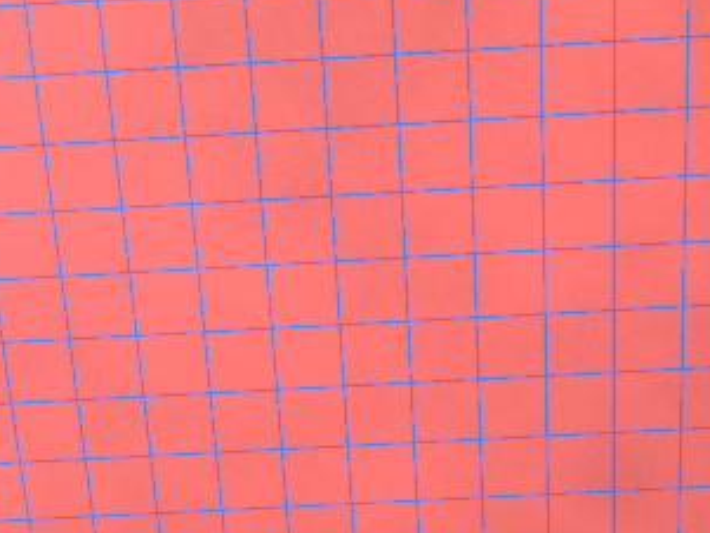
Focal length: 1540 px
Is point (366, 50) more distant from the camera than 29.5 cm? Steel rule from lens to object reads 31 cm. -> Yep.
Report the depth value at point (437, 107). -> Approx. 31.4 cm.
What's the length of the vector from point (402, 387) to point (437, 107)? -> Approx. 6.4 cm.
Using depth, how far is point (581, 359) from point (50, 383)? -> Approx. 11.6 cm.
